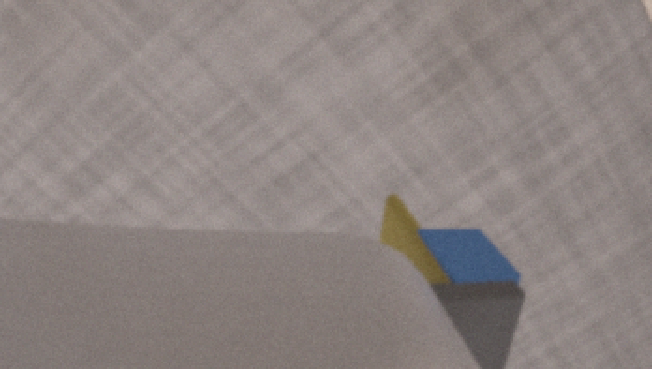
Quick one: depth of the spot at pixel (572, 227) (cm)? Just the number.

19.3

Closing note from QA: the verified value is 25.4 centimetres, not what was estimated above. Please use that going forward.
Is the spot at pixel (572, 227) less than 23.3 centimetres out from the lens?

No.

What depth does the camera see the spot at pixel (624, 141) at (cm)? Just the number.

23.3

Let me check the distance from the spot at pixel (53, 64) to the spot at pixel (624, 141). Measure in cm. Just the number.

21.6

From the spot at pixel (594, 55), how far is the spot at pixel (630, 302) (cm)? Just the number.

13.7

